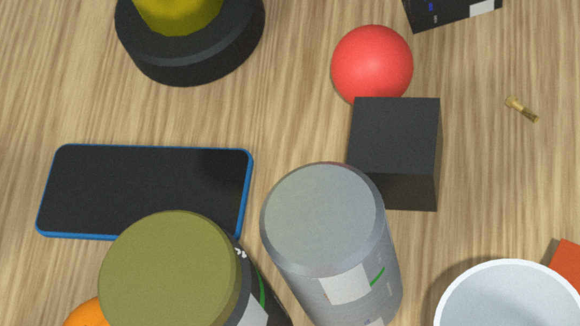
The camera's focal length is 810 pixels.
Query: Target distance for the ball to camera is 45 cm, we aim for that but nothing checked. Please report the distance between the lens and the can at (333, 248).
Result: around 41 cm
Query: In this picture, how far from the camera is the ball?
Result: around 53 cm
